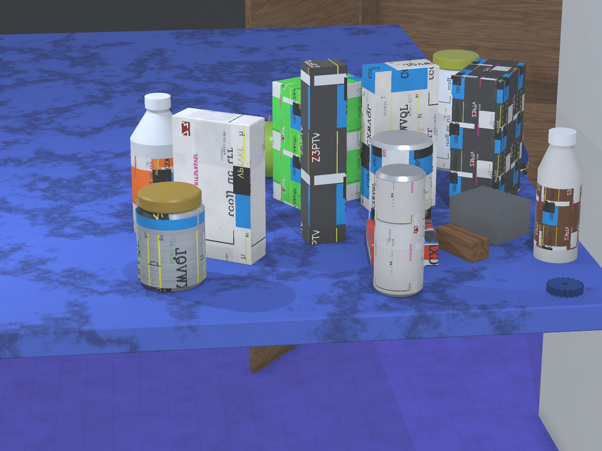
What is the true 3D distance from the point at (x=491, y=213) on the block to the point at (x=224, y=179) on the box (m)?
0.31 m
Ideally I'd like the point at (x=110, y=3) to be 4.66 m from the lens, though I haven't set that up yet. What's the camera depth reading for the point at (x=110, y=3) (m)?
4.57 m
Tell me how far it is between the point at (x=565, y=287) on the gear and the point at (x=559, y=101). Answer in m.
1.42 m
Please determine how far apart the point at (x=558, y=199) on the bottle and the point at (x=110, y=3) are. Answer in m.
3.1 m
